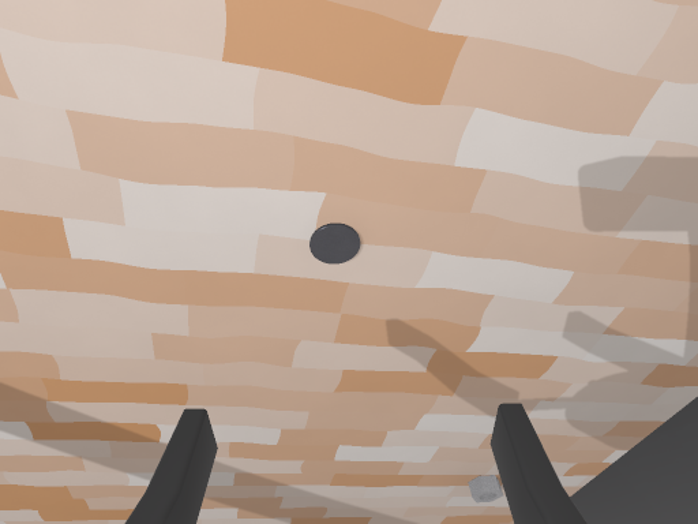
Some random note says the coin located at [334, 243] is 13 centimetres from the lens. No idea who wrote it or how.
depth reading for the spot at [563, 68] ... 17 centimetres
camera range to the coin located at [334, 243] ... 21 centimetres
